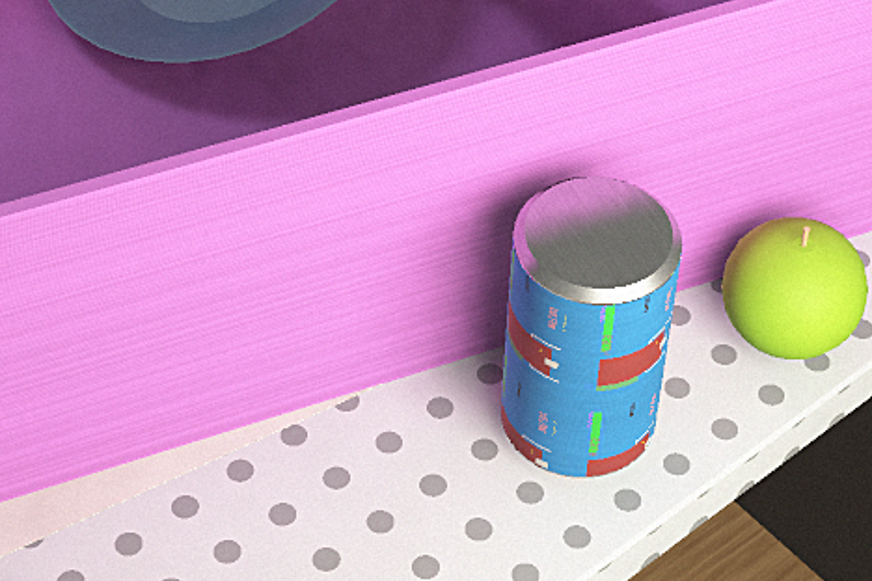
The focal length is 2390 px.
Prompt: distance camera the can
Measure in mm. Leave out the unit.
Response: 921

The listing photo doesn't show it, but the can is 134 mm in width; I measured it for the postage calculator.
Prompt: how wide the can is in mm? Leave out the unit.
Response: 134

